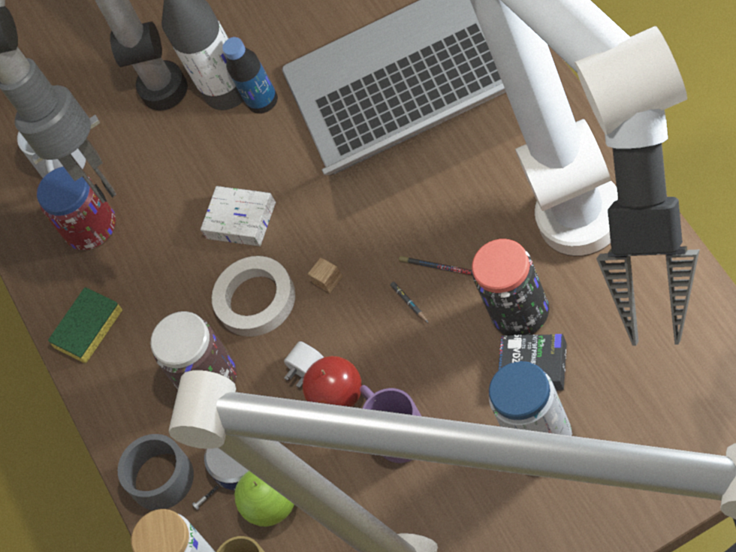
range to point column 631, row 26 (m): 3.85
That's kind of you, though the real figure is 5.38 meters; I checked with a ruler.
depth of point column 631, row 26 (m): 5.38
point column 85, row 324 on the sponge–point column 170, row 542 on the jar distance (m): 0.64
